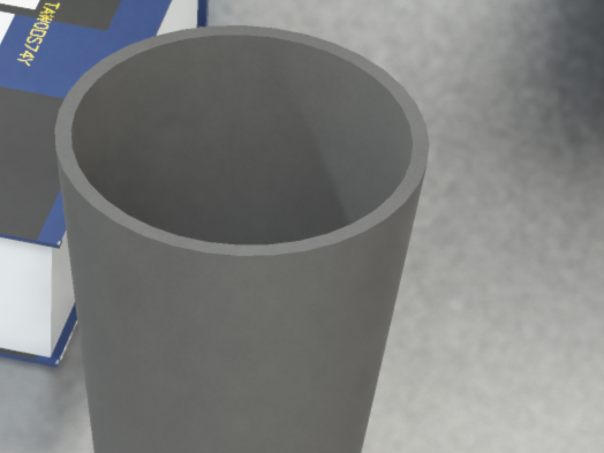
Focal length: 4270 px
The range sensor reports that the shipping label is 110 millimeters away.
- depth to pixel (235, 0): 975 millimeters.
